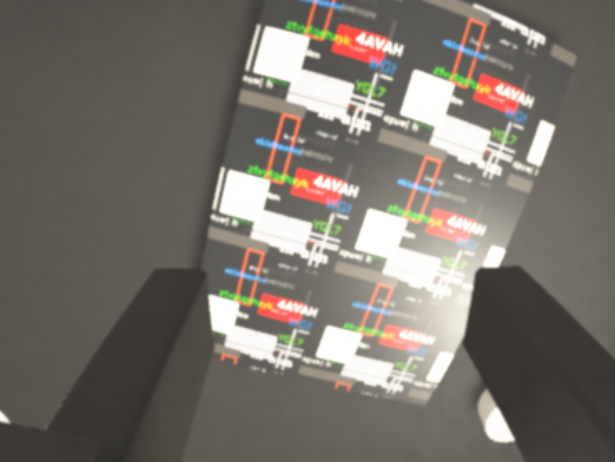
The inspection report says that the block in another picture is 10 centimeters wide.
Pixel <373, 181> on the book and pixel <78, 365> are 23.3 centimeters apart.
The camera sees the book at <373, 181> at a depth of 20.4 centimeters.
